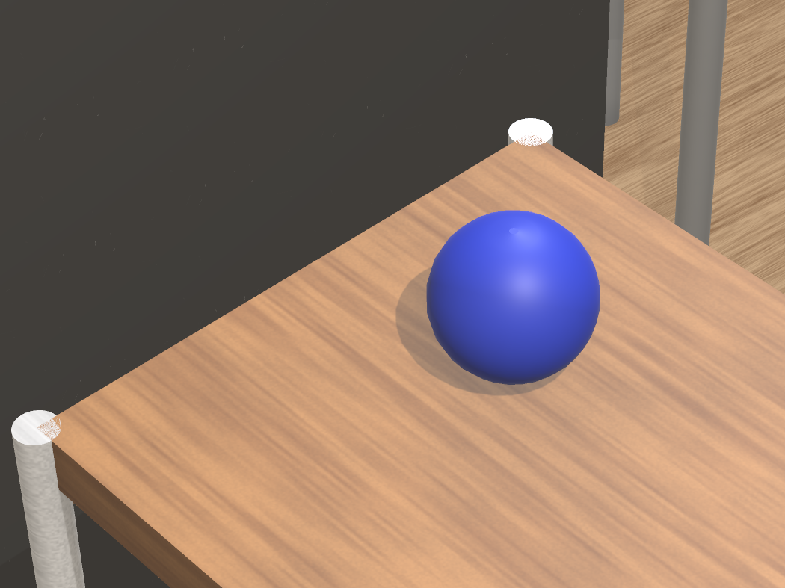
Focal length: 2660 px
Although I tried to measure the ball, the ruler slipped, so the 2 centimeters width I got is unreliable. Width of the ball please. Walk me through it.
Depth ~ 60.0 cm
Edge pixels: (443, 247), (583, 348)
Apparent size = sqrt((583 - 443)**2 + (348 - 247)**2) = 173 px
Real size = depth * apparent size / focal length = 60.0 * 173 / 2660 = 3.9 cm
